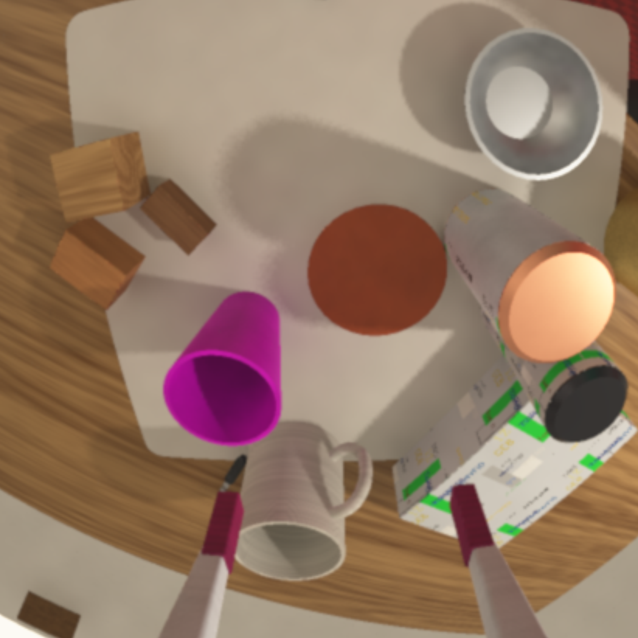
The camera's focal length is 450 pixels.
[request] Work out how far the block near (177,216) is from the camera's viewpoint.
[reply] 27.5 centimeters.
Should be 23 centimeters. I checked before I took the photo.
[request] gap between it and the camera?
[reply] 23 centimeters.
